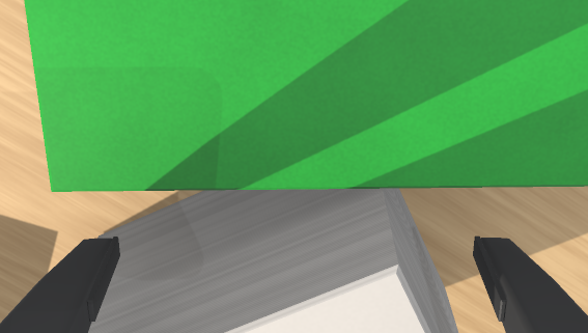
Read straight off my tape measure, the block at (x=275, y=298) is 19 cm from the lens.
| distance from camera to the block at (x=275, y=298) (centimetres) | 19 |
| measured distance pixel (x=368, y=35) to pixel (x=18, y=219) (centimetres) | 15.6 |
